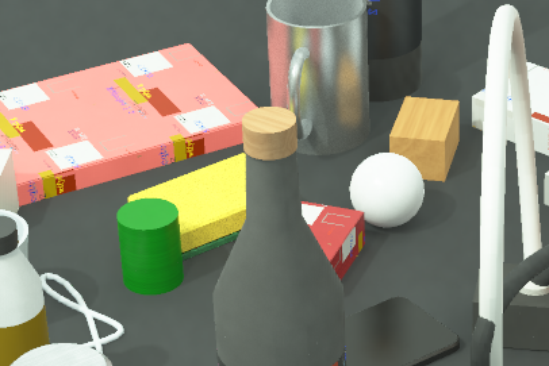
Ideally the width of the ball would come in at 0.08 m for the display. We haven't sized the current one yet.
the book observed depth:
1.8 m
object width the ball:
0.06 m
